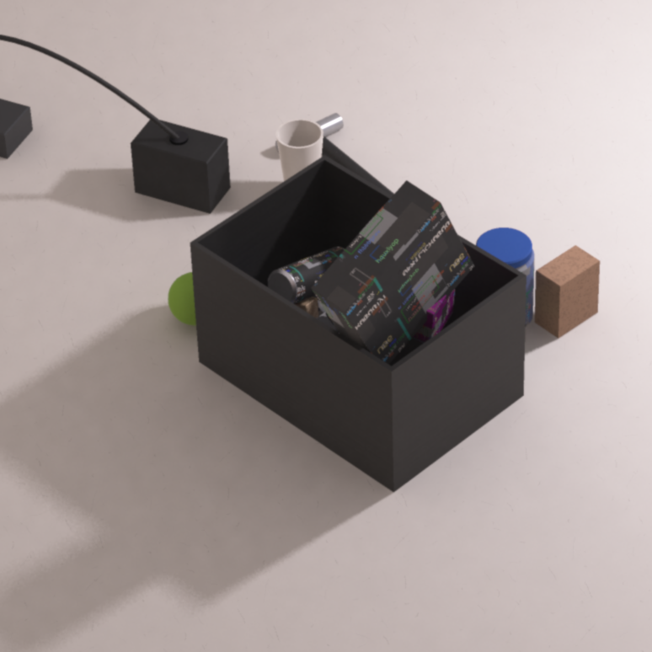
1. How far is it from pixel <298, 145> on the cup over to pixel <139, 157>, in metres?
~0.24 m
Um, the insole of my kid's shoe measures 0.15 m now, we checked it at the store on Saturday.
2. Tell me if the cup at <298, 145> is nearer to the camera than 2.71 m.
no
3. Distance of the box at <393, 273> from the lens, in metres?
~3.83 m
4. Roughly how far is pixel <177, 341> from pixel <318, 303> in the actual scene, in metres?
~0.25 m
